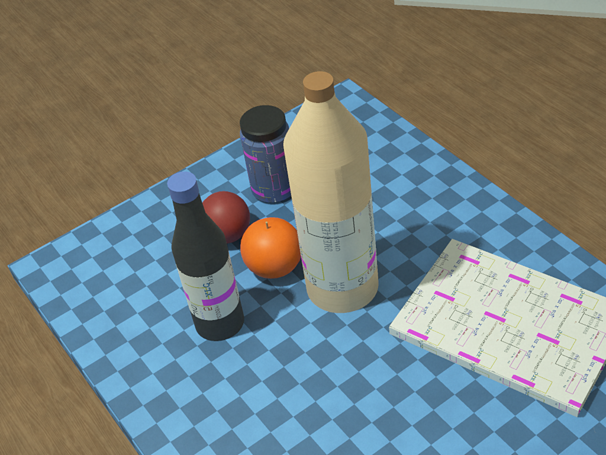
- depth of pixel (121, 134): 243.4 centimeters
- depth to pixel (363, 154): 99.2 centimeters
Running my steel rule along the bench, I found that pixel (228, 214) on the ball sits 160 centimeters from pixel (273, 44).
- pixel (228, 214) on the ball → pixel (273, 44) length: 160 centimeters
